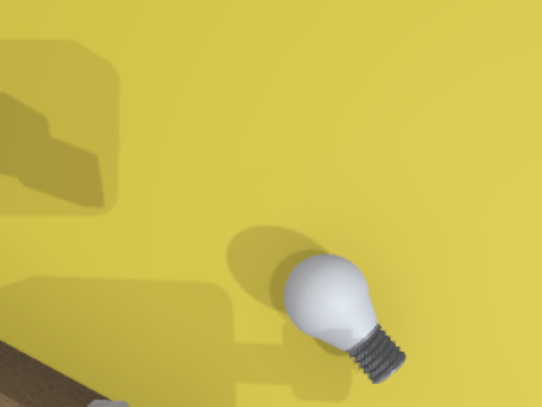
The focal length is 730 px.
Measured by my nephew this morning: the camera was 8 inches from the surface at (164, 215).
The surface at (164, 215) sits 8 inches from the camera.
